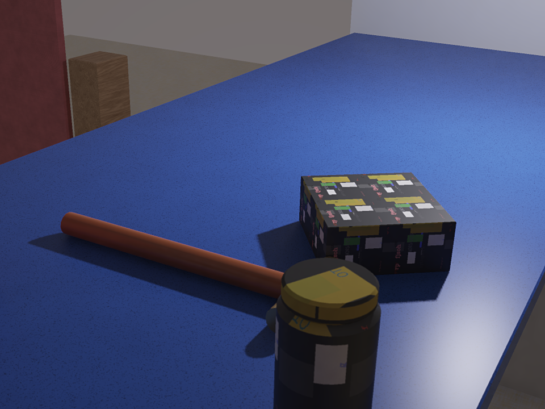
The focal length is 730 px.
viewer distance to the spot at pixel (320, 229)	29 inches
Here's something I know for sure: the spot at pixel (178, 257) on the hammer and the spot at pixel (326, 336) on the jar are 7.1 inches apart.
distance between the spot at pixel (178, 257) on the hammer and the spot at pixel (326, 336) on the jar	7.1 inches
